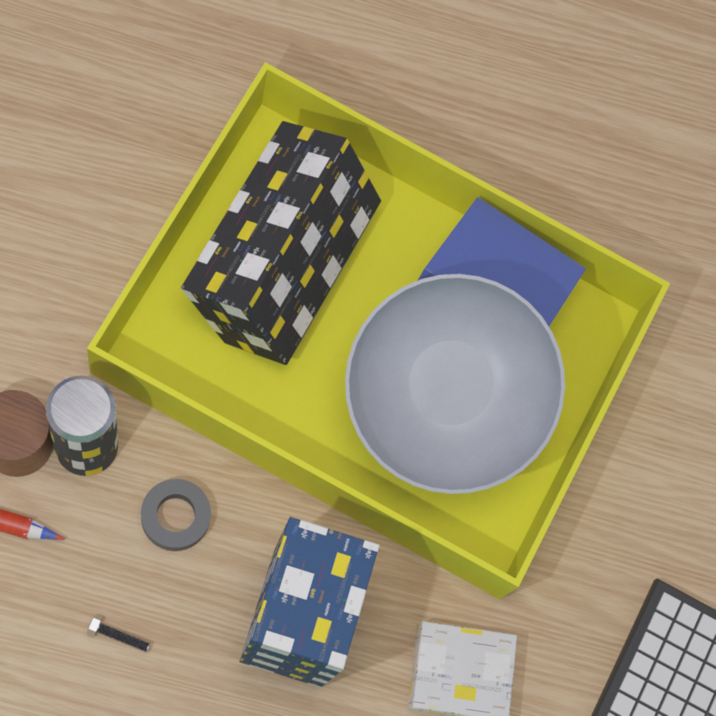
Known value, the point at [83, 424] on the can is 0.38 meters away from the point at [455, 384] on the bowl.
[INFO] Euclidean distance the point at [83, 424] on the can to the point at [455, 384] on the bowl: 0.38 meters
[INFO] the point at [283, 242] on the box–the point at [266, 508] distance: 0.28 meters
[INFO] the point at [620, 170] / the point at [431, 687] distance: 0.62 meters
